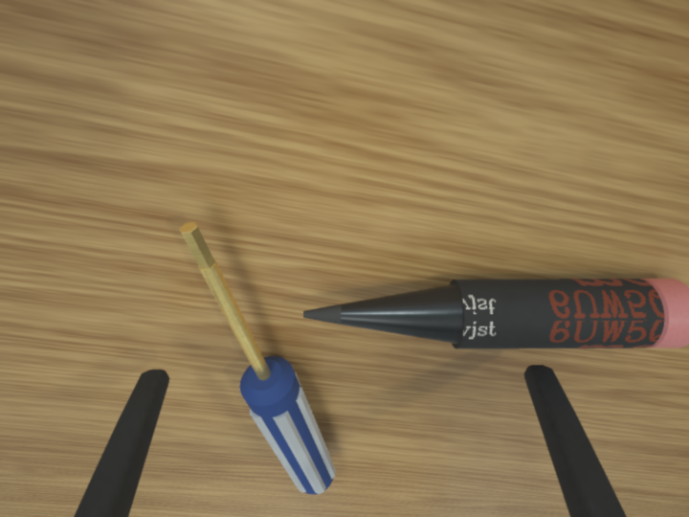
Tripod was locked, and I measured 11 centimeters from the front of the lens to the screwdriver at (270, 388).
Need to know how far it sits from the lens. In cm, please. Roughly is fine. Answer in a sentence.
The depth at the screwdriver at (270, 388) is 11 centimeters.
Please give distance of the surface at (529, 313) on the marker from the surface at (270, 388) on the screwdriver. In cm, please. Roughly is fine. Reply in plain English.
Straight-line distance, the surface at (529, 313) on the marker to the surface at (270, 388) on the screwdriver: 7 centimeters.
